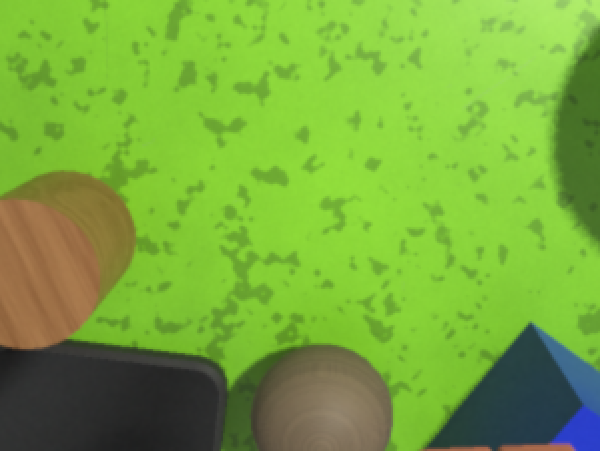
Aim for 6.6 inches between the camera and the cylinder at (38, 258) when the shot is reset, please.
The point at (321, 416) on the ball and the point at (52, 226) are 3.2 inches apart.
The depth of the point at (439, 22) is 9.2 inches.
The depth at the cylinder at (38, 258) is 8.4 inches.
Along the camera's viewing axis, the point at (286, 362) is 9.3 inches out.
